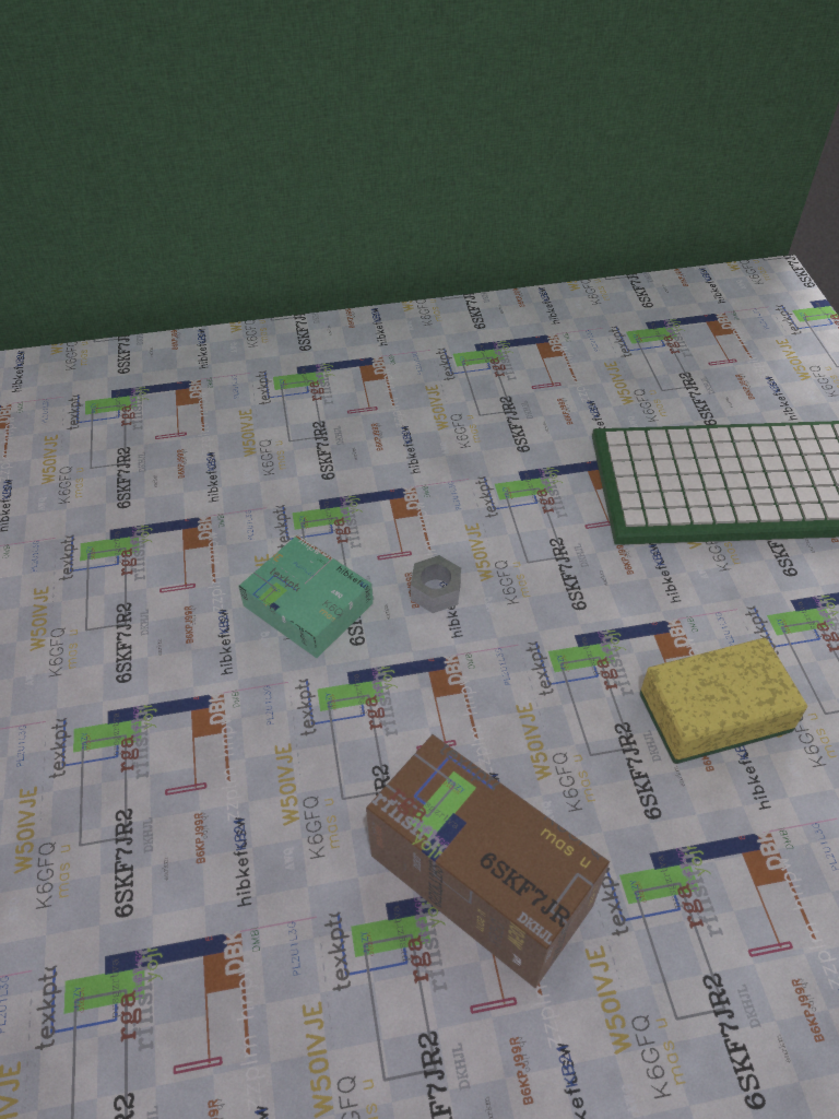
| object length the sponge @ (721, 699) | 10.2 cm |
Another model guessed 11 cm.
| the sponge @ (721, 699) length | 10.2 cm |
